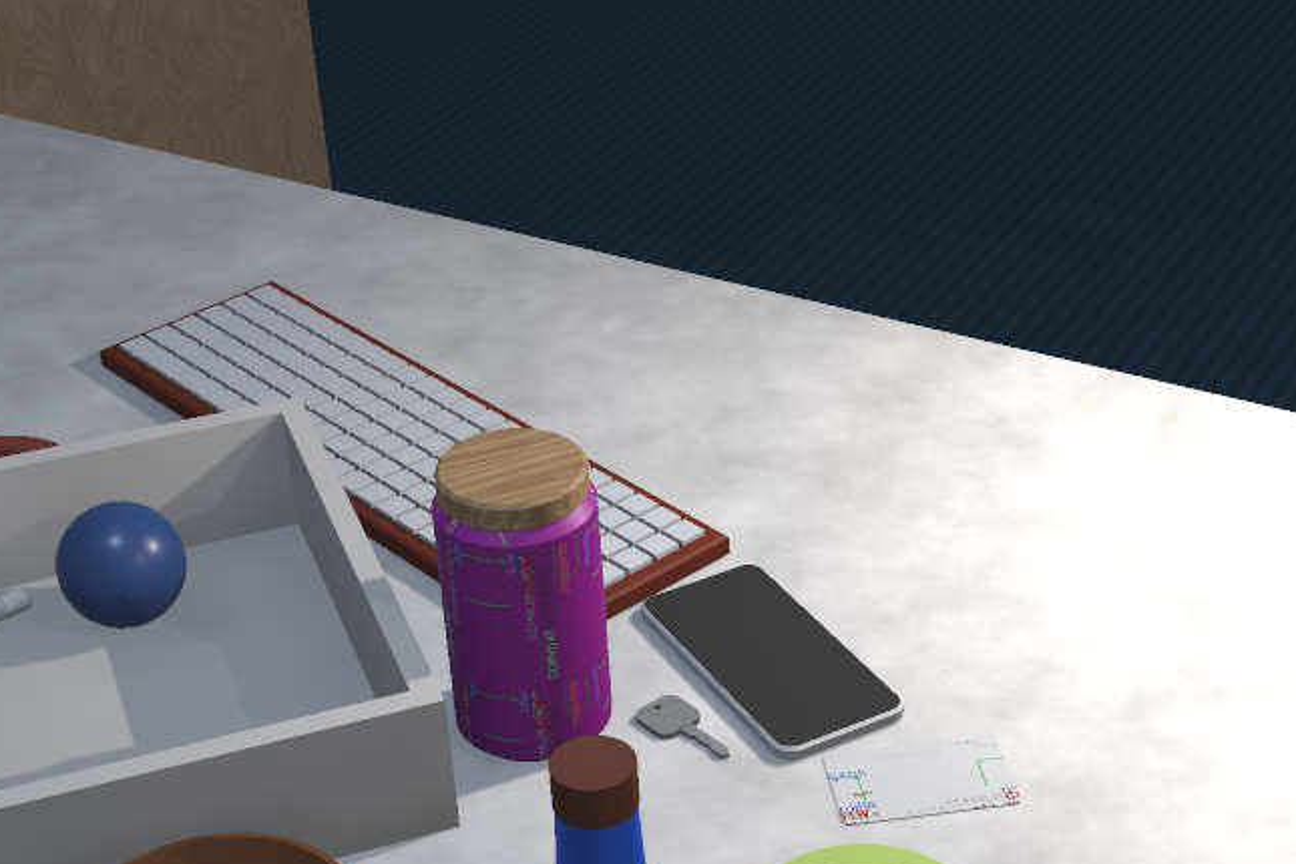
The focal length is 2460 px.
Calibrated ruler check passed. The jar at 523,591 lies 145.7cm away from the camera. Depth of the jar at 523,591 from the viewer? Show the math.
Distance from the camera = 145.7 cm (your figure)
No estimate is needed, so the answer is 145.7 cm.
